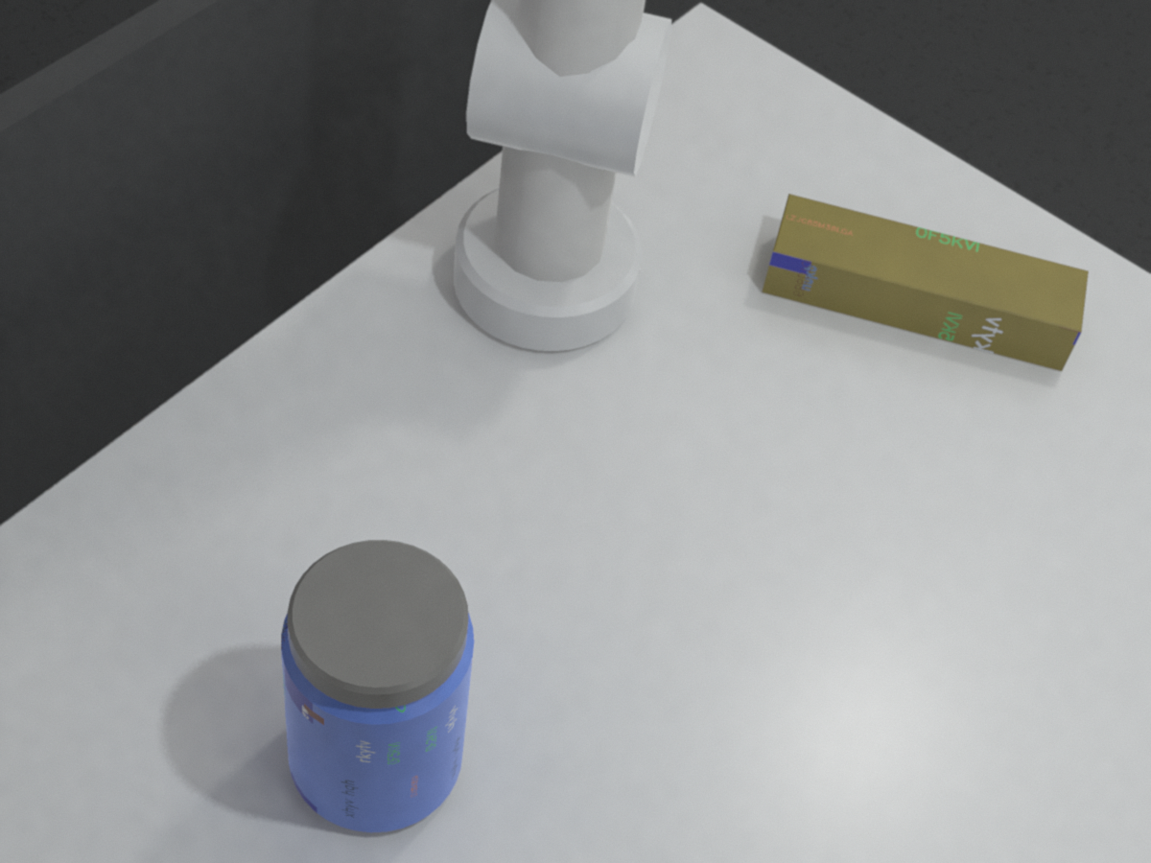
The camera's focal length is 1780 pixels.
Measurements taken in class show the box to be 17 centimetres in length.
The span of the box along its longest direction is 17 centimetres.
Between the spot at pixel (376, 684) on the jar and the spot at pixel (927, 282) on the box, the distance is 42.8 centimetres.
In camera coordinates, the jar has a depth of 68.1 centimetres.
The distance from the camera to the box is 96.4 centimetres.
